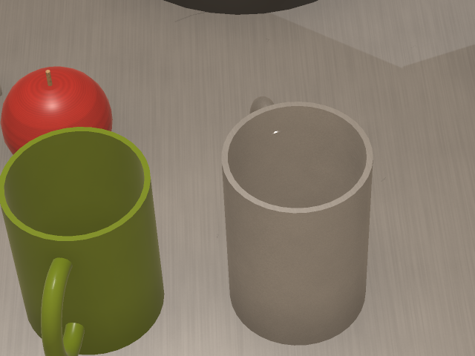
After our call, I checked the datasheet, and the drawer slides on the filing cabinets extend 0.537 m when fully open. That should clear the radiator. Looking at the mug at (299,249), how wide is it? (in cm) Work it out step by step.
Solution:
Distance ~ 70.5 cm
Opposite edges: (225, 218), (369, 225)
Span in pixels = sqrt((369 - 225)**2 + (225 - 218)**2) = 144 px
Focal length ~ 1440 px
True span = distance * span in pixels / focal length = 70.5 * 144 / 1440 = 7.0 cm
